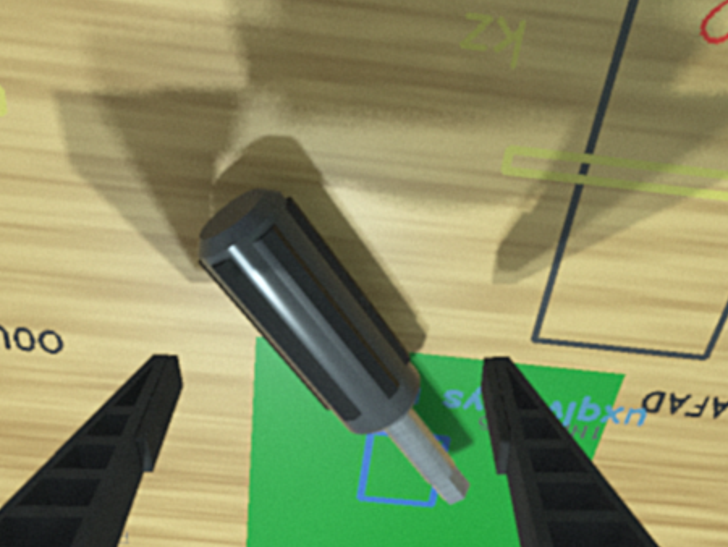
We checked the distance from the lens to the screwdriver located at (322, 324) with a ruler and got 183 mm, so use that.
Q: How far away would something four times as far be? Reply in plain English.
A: Going by the figure you gave, it's 732 mm.
